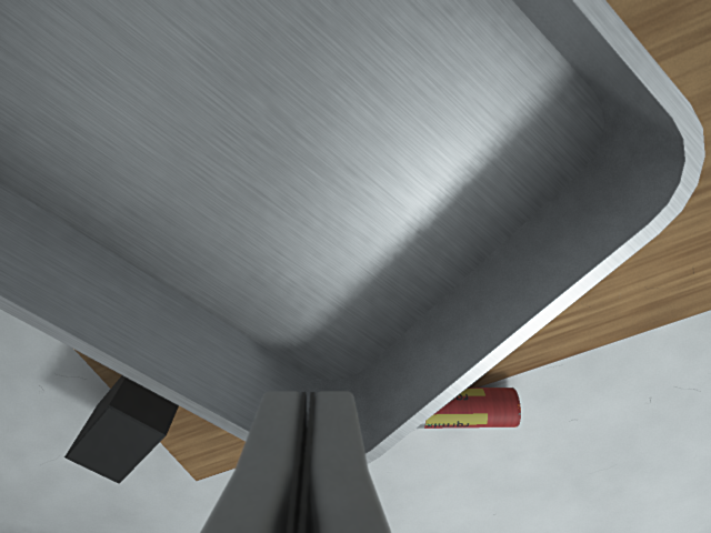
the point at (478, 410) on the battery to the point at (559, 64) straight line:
16.8 centimetres
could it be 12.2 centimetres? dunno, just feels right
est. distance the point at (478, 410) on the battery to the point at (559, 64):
16.8 centimetres
